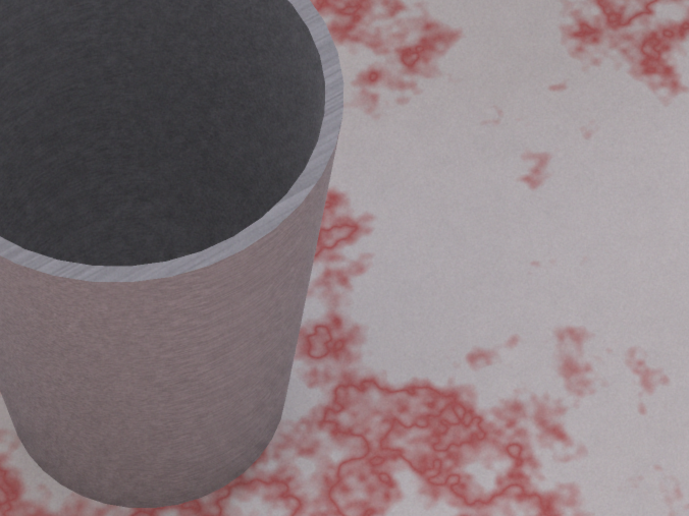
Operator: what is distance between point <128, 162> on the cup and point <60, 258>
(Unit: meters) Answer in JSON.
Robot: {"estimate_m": 0.024}
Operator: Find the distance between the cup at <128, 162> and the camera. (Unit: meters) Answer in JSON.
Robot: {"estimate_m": 0.705}
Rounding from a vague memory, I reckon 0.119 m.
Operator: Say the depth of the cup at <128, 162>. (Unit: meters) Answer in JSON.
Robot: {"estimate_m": 0.705}
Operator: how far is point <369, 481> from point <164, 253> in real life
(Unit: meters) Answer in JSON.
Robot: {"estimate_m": 0.057}
